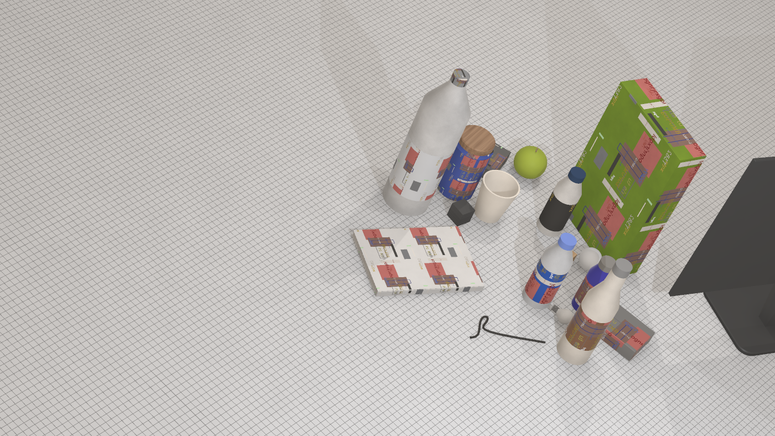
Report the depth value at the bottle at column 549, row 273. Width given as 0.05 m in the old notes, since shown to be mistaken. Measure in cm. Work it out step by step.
True size ≈ 5.4 cm
Endpoints: (537, 263), (564, 277)
Apparent size = sqrt((564 - 537)^2 + (277 - 263)^2) = 30 px
Focal length ≈ 1830 px
Distance = focal length * true size / apparent size = 1830 * 5.4 / 30 = 329.4 cm
